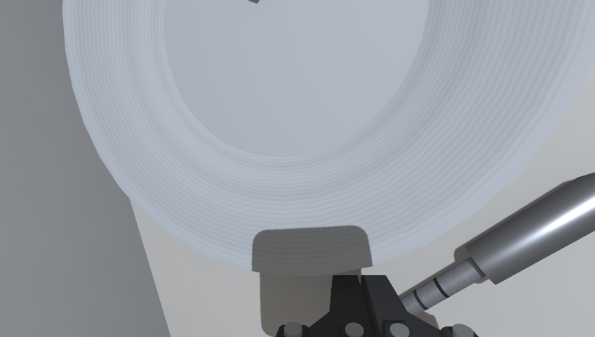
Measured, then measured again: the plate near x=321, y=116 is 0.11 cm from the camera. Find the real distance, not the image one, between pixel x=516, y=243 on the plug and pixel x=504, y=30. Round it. Approx. 0.05 m
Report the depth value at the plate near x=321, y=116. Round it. It looks closer to 0.11 m, so I'd double-check that 0.11 cm.
